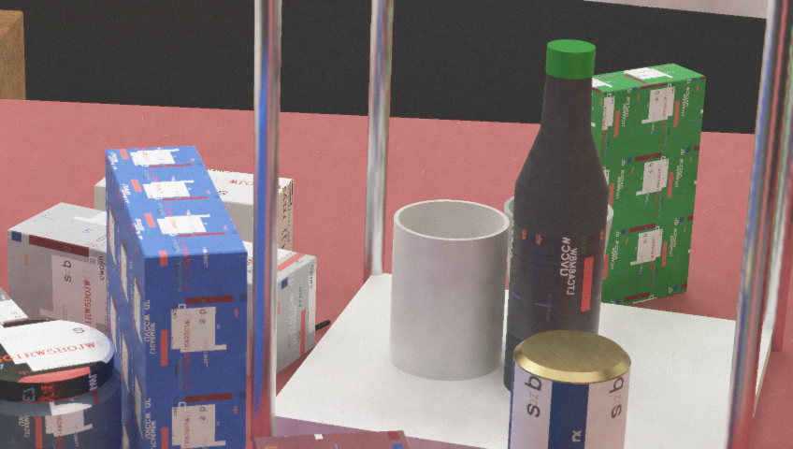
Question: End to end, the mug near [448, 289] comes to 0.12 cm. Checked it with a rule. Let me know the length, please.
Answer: I think there's been a mix-up: it looks like 0.12 metres, not 0.12 cm.

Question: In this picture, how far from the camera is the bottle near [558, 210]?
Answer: 1.28 metres.

